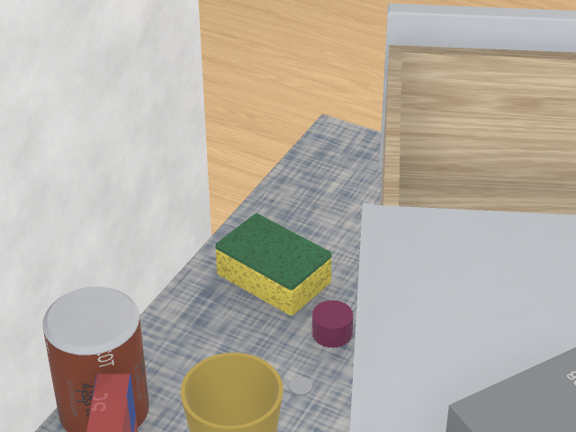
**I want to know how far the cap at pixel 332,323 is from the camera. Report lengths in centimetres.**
about 107.4 centimetres

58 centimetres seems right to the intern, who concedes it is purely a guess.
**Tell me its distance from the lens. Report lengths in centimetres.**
about 107.4 centimetres

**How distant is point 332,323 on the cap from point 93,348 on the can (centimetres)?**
about 23.2 centimetres

